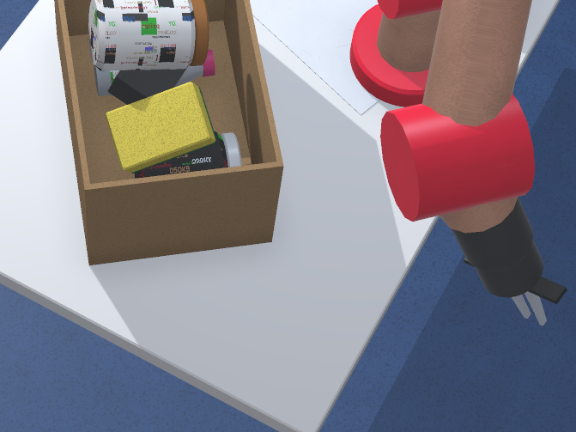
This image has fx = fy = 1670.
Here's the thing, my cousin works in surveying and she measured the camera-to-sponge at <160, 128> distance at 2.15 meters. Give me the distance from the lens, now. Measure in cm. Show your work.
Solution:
Distance from the camera = 215.0 cm (given)
No estimate is needed, so the answer is 215.0 cm.
